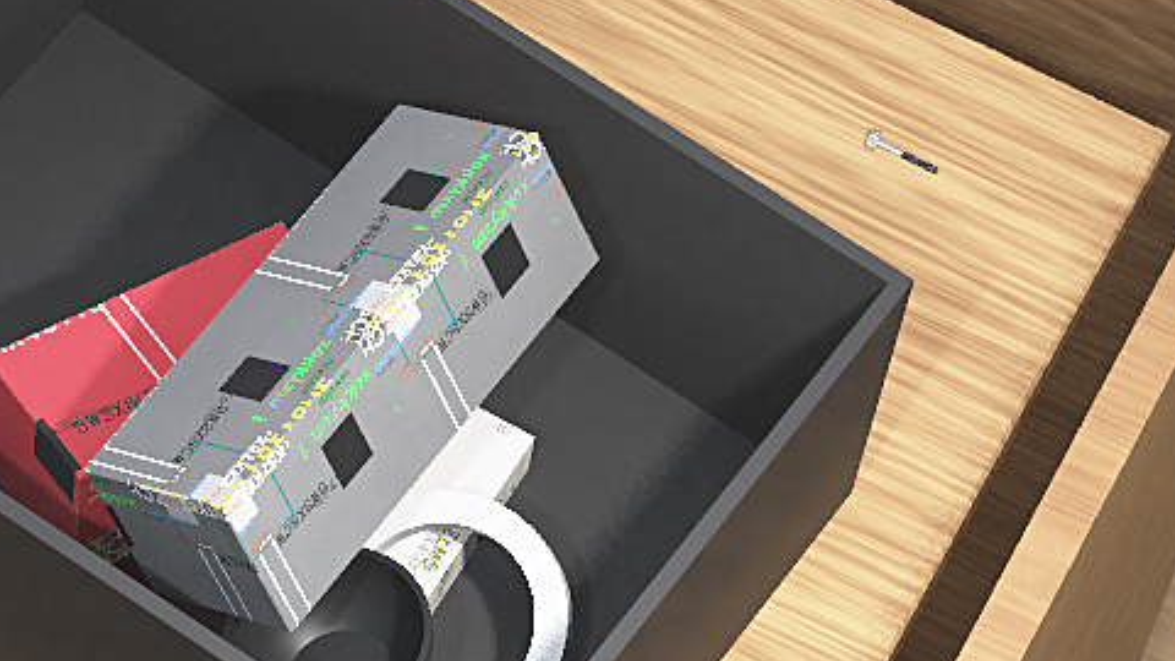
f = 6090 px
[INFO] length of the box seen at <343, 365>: 0.23 m
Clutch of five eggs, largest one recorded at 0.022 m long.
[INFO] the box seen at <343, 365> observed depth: 2.31 m
